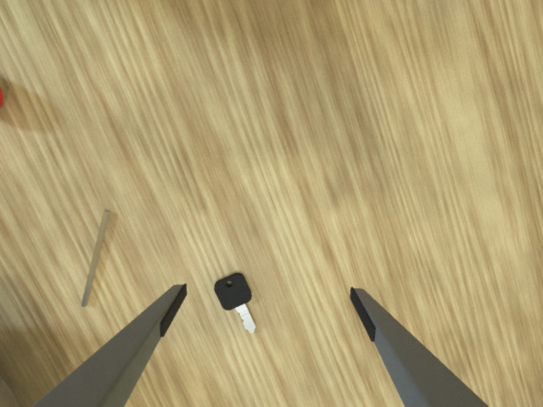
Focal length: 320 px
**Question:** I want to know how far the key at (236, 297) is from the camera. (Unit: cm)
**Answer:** Somewhere near 19.5 cm.

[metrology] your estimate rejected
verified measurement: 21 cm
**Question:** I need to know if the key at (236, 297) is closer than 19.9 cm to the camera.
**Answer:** No.

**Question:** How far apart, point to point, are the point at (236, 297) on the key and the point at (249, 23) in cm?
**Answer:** 17.3 cm

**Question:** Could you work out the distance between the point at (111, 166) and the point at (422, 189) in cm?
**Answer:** 20.3 cm

